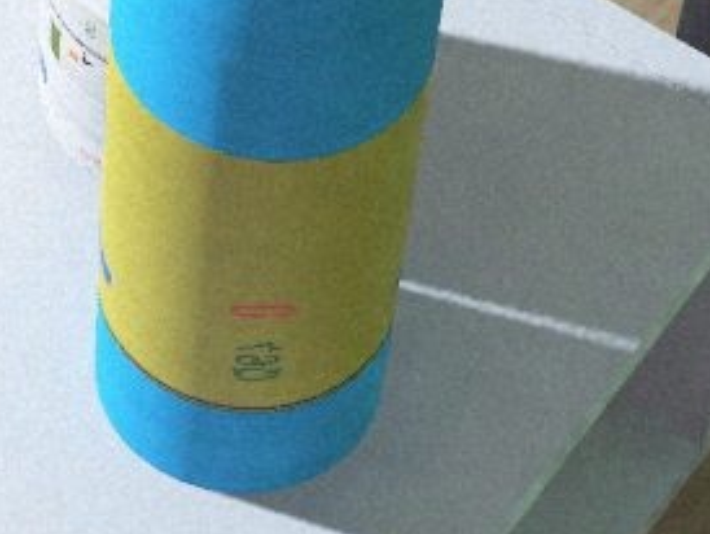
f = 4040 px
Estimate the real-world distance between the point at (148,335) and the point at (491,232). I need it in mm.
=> Approximately 133 millimeters
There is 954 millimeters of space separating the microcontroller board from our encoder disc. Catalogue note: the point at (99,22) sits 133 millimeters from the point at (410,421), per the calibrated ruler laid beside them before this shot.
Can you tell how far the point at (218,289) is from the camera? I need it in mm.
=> Approximately 959 millimeters
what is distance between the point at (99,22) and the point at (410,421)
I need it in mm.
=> 133 millimeters
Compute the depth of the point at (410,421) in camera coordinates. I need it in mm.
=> Approximately 1054 millimeters
